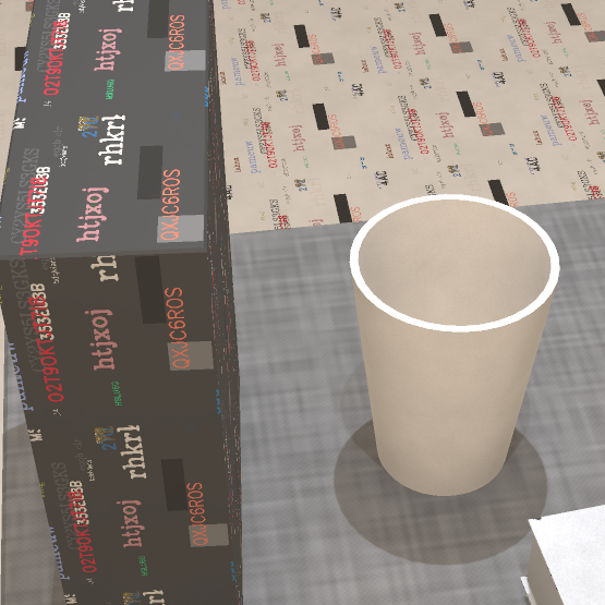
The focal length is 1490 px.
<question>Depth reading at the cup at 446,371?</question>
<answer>51.5 cm</answer>
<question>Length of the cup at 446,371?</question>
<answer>11.3 cm</answer>
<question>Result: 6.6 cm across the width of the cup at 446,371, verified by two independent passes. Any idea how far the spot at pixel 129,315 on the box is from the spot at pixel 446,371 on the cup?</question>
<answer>16.1 cm</answer>
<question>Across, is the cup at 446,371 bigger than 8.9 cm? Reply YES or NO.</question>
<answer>NO</answer>
